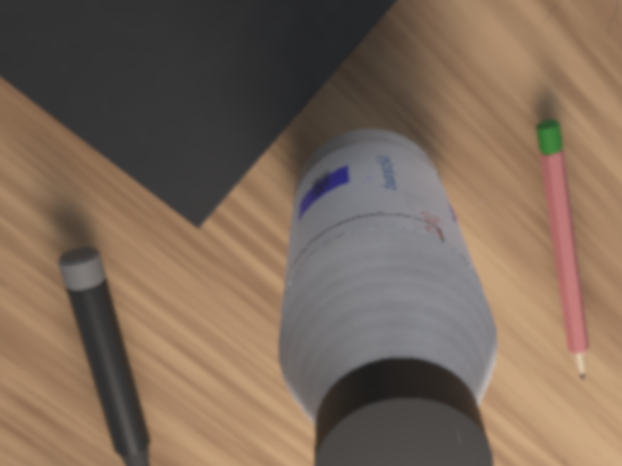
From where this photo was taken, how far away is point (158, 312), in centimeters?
27.4 cm
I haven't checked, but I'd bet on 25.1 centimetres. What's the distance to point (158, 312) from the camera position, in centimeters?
27.4 cm
